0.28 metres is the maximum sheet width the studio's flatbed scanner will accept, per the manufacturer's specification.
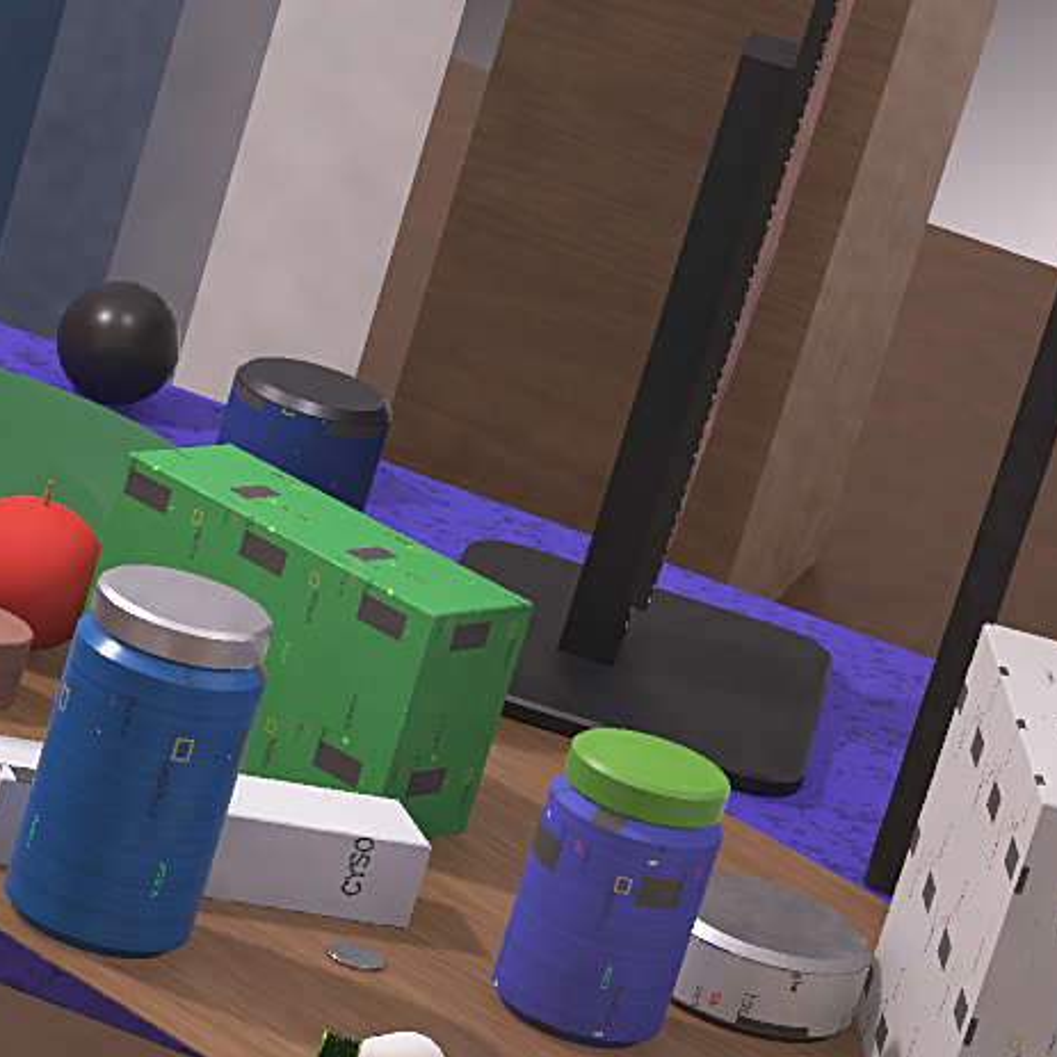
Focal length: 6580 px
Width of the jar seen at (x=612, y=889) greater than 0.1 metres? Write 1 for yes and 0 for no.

0

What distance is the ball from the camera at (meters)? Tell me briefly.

Depth: 2.97 metres.

